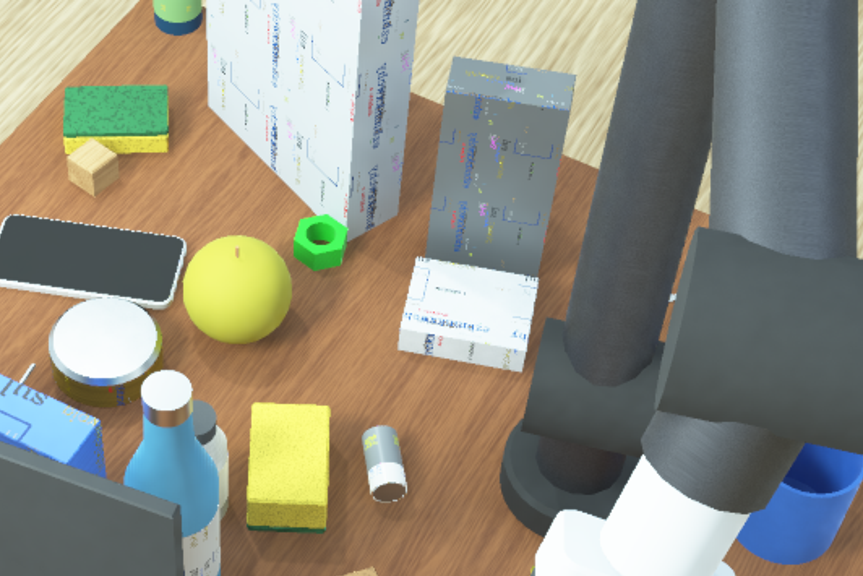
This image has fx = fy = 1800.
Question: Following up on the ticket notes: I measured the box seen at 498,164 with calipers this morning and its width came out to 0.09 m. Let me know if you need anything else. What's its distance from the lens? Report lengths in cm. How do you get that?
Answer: True span = 9.0 cm (from the question)
Opposite edges: (438, 156), (556, 176)
Span in pixels = sqrt((556 - 438)^2 + (176 - 156)^2) = 120 px
Distance = focal length * true span / span in pixels = 1800 * 9.0 / 120 = 135.0 cm
